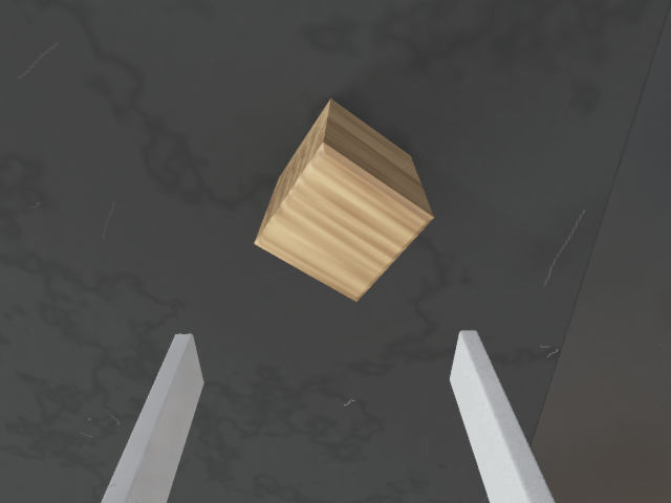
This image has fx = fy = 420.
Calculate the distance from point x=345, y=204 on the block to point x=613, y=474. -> 84.6 inches.
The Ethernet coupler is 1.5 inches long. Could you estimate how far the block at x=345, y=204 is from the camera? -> 3.6 inches.
